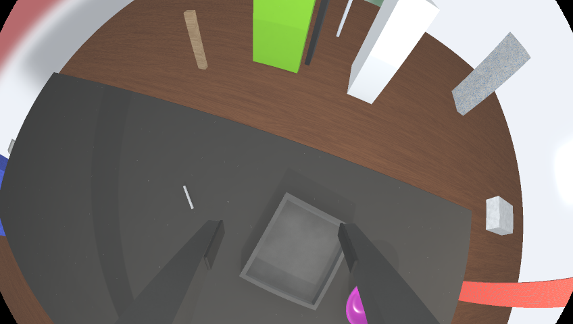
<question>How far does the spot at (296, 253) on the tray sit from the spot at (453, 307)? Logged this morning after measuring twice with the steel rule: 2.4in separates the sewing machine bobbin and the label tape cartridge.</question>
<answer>20in.</answer>
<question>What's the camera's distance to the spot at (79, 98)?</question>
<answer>15in.</answer>
